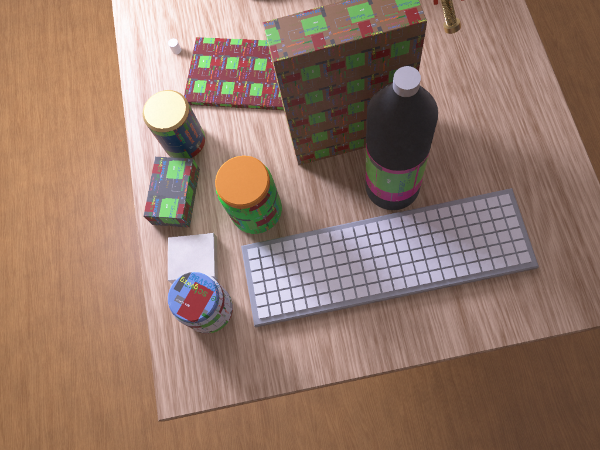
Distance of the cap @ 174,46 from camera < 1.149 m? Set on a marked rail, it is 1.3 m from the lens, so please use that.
no

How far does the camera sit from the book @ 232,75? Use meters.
1.276 m

